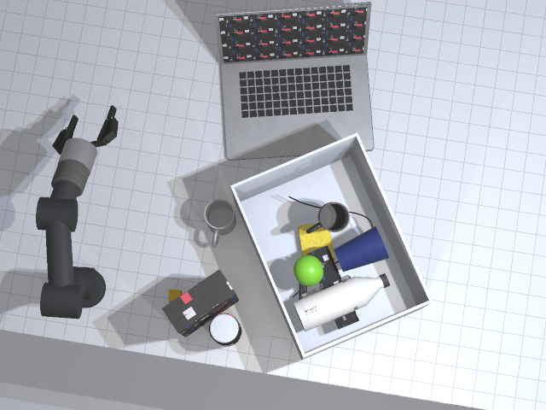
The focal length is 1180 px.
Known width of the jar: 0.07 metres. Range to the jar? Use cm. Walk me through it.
Real span = 7.0 cm (from the question)
Opposite edges: (213, 318), (236, 341)
Span in pixels = √((236 − 213)² + (341 − 318)²) = 33 px
Distance = focal length × real span ÷ span in pixels = 1180 × 7.0 ÷ 33 = 250.3 cm
